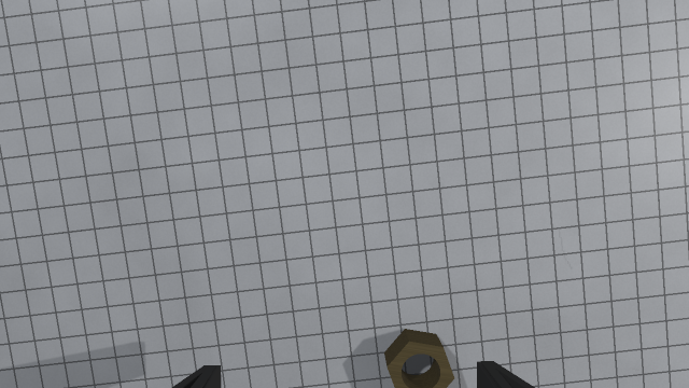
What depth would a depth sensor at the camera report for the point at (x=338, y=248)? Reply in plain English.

The depth is 182 mm.

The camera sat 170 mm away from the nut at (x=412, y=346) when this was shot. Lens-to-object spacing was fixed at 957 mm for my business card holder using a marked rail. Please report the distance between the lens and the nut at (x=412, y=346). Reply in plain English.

No need to estimate: it's 170 mm.

